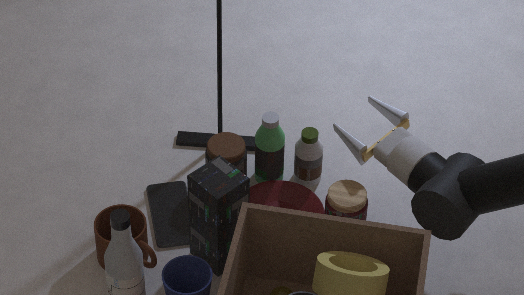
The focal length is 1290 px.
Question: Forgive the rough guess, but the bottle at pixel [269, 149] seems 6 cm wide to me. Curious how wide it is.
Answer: I'd say 5 cm.

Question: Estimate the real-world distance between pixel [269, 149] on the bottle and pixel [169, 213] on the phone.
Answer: Estimated: 21 cm.

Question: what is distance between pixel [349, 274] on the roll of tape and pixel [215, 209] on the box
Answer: Somewhere around 25 cm.

